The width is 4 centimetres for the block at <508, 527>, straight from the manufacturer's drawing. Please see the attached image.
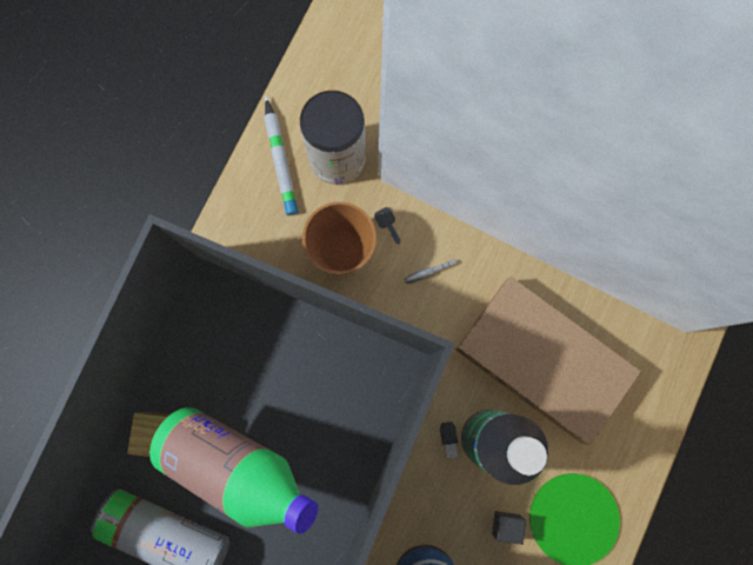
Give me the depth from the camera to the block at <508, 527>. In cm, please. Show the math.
True size = 4.0 cm (given)
Edge pixels: (494, 525), (524, 530)
Size in the image = √((524 − 494)² + (530 − 525)²) = 30 px
Focal length ≈ 690 px
Distance from the camera = focal length × true size ÷ size in the image = 690 × 4.0 ÷ 30 = 92.0 cm
